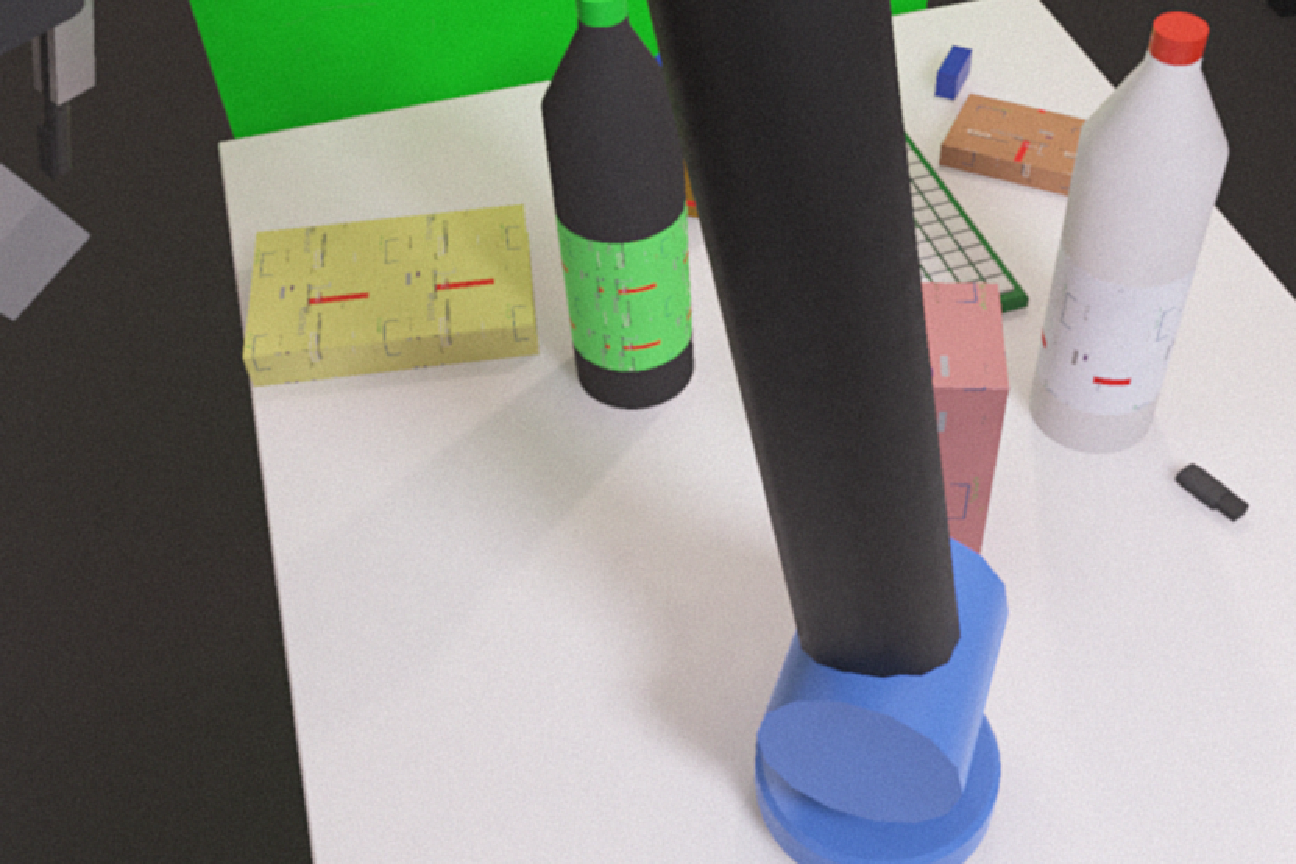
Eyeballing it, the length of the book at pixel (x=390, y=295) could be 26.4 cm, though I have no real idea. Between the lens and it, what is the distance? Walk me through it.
True span ≈ 21.1 cm
Opposite edges: (248, 310), (532, 280)
Span in pixels = sqrt((532 - 248)^2 + (310 - 280)^2) = 286 px
Focal length ≈ 1460 px
Depth = focal length * true span / span in pixels = 1460 * 21.1 / 286 = 107.7 cm
